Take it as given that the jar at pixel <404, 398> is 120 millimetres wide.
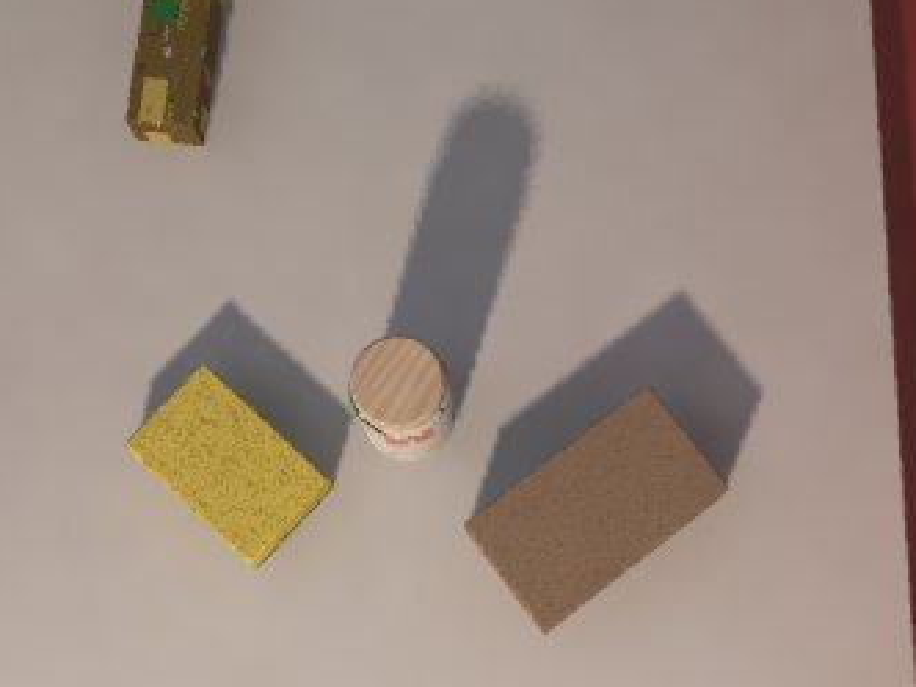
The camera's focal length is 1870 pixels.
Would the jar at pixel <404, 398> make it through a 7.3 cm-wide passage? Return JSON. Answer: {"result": false}
